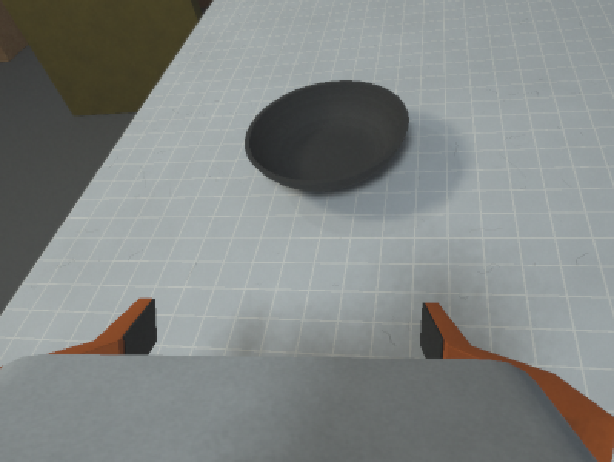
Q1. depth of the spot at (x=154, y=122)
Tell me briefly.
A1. 0.391 metres.

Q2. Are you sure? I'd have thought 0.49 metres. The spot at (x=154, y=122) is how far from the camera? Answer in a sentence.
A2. The spot at (x=154, y=122) sits about 0.391 metres away.

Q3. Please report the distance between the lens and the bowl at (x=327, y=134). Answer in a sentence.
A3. It's roughly 0.332 metres from the lens.

